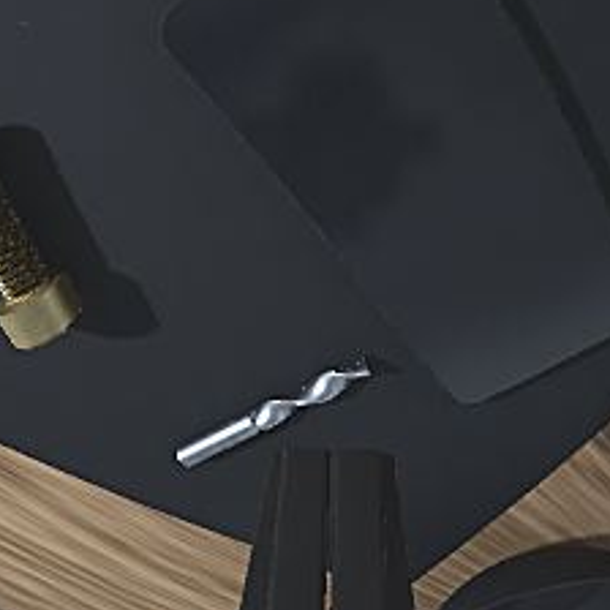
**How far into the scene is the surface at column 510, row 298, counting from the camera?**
16.1cm

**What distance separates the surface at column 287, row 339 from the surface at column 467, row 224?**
6.6cm

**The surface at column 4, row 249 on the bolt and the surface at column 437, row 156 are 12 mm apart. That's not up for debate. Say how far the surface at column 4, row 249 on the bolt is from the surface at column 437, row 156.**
That 12 mm doesn't fit this picture. I'd estimate 11.6cm.

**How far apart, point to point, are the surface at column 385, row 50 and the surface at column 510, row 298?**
7.6cm

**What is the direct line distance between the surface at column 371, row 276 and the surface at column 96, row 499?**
15.5cm

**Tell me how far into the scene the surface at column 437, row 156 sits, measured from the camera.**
14.2cm

